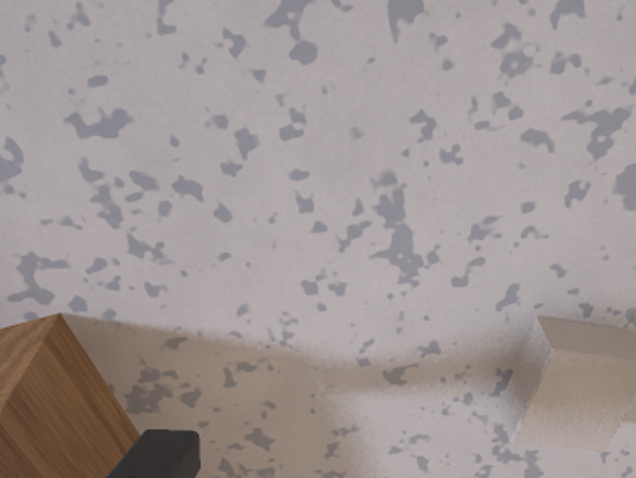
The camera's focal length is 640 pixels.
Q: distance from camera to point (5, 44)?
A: About 0.11 meters.
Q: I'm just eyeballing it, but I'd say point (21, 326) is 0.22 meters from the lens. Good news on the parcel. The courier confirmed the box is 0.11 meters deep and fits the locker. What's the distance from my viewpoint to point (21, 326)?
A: About 0.136 meters.
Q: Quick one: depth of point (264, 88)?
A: About 0.113 meters.
